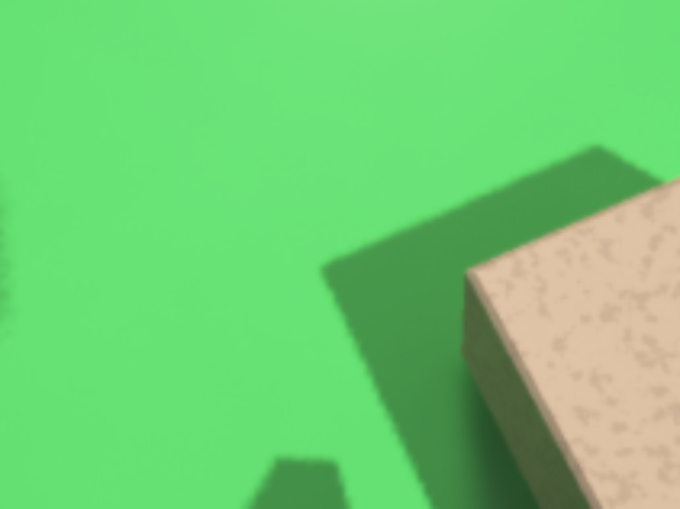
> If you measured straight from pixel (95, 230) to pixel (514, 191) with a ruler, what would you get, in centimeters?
6.5 centimeters
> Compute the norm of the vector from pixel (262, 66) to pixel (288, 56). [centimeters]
0.5 centimeters
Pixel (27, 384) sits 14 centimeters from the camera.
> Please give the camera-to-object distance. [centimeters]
14 centimeters
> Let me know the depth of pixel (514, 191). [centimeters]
14.4 centimeters
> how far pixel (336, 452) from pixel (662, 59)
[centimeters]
7.2 centimeters
